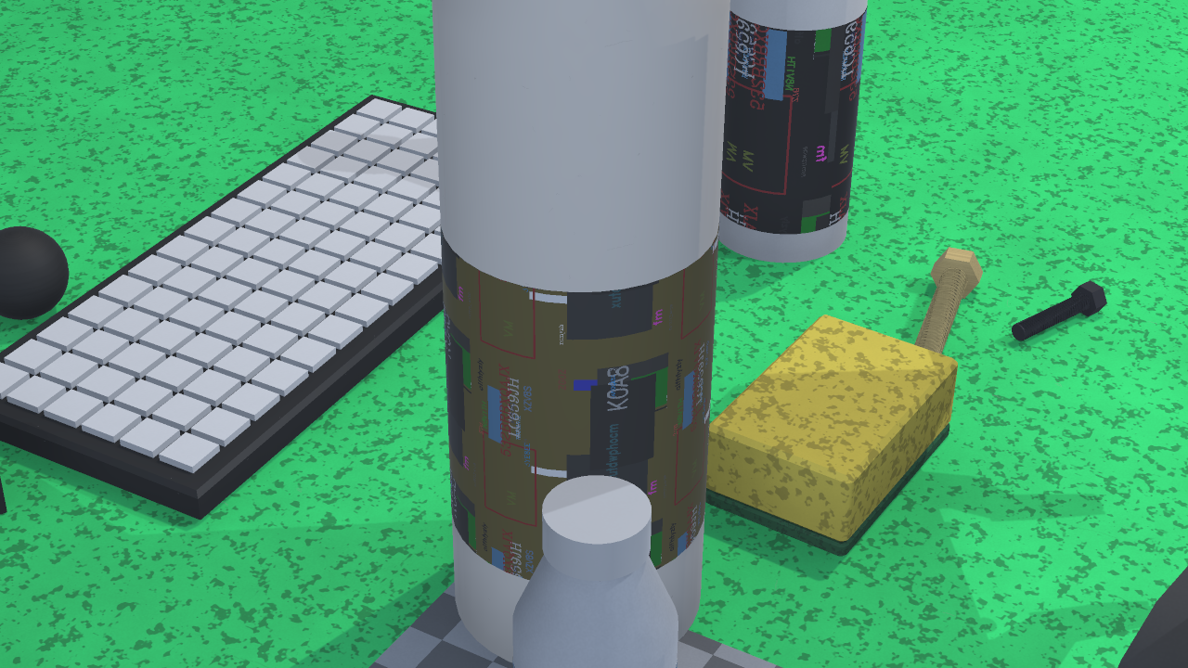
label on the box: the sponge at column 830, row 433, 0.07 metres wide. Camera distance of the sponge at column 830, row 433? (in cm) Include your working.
Real size ≈ 7.0 cm (as stated)
Edges: (762, 373), (900, 490)
Size in the image = sqrt((900 - 762)^2 + (490 - 373)^2) = 181 px
Focal length ≈ 2030 px
Distance = focal length * real size / size in the image = 2030 * 7.0 / 181 = 78.5 cm
